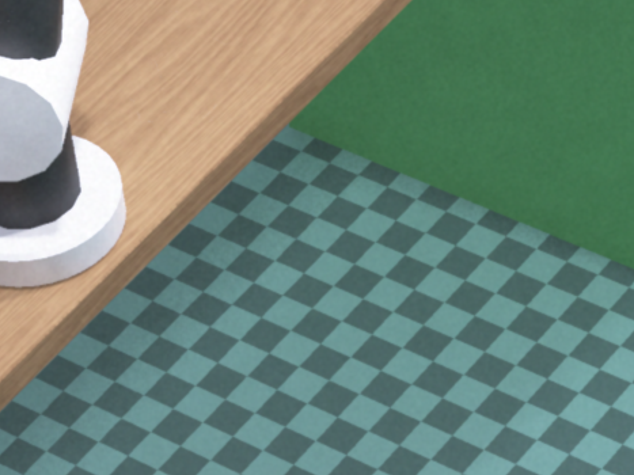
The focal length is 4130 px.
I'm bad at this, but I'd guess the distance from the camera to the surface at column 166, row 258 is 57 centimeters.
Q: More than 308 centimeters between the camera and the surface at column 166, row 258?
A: Yes.
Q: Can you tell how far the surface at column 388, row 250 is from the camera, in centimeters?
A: The camera is 426 centimeters from the surface at column 388, row 250.
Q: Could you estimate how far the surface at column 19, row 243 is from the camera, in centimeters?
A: The camera is 310 centimeters from the surface at column 19, row 243.
